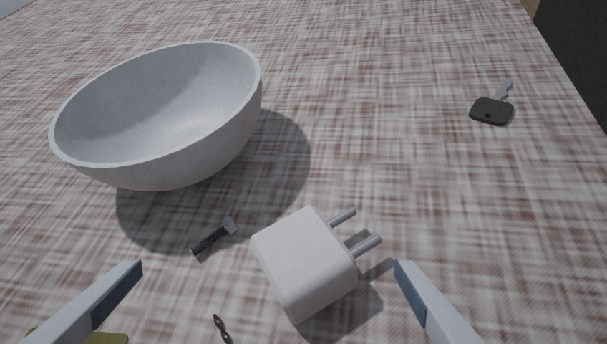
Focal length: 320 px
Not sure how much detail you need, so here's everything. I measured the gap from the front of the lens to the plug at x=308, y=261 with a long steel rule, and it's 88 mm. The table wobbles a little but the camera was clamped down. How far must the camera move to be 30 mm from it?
58 mm
